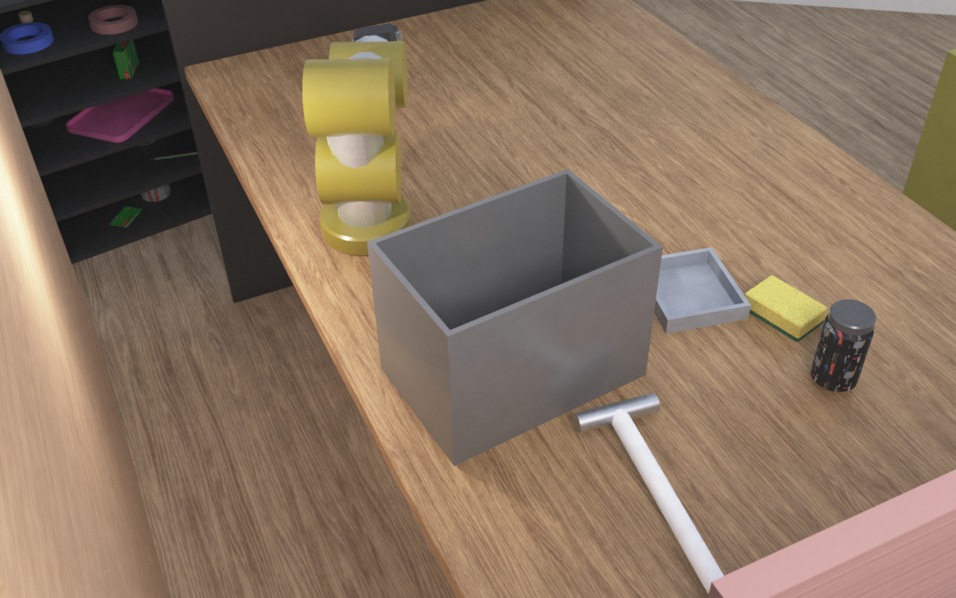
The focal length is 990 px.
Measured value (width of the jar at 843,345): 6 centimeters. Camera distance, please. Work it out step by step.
Actual size ~ 6.0 cm, as given
Endpoints: (820, 337), (866, 353)
Size in pixels = sqrt((866 - 820)**2 + (353 - 337)**2) = 49 px
Depth = focal length * actual size / size in pixels = 990 * 6.0 / 49 = 121.2 cm
